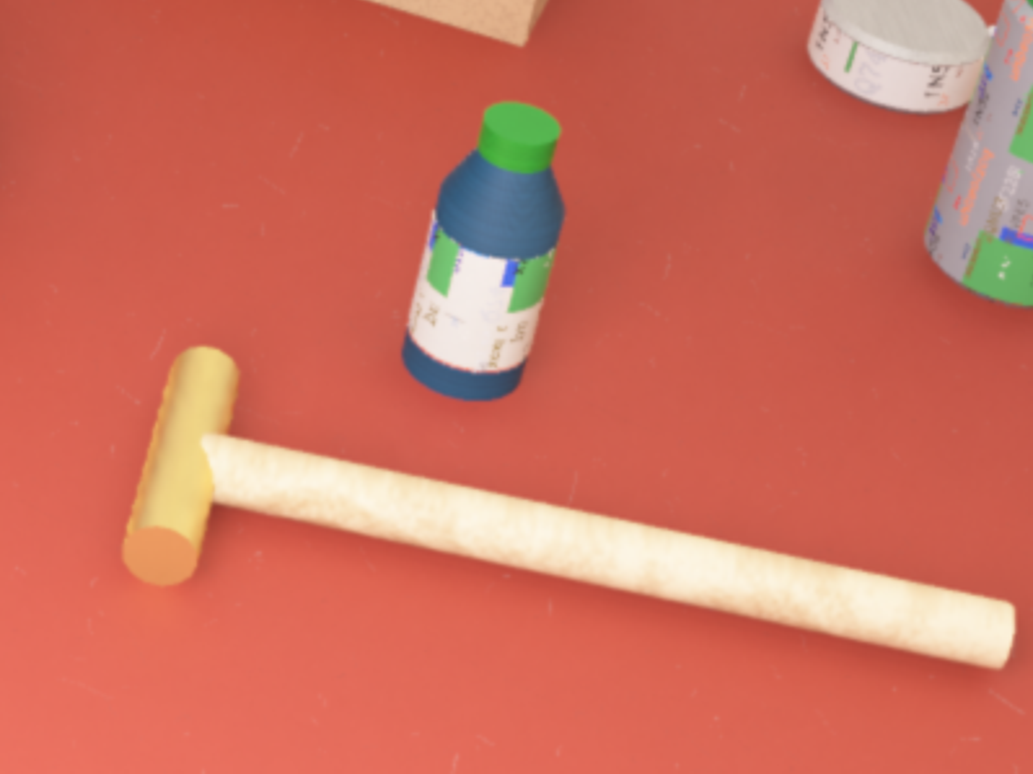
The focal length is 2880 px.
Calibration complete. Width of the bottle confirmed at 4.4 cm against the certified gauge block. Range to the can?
That's 124.4 cm.
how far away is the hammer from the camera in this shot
93.8 cm.
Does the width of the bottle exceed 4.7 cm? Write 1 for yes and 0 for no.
0
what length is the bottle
11 cm.
